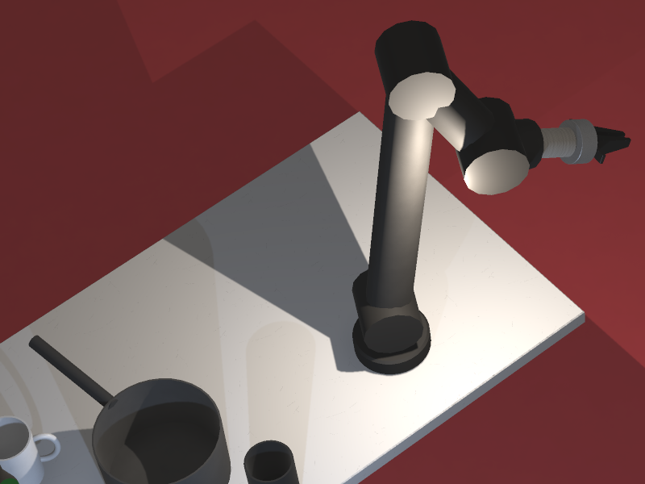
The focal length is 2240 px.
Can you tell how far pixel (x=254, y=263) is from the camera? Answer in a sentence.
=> It's 12.2 ft away.
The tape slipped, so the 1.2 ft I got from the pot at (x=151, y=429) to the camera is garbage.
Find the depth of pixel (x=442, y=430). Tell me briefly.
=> Roughly 14.4 ft from the viewpoint.
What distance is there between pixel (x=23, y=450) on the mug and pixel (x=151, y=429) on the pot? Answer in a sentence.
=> That's roughly 0.7 ft.
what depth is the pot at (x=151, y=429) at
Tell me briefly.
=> Depth: 11.6 ft.
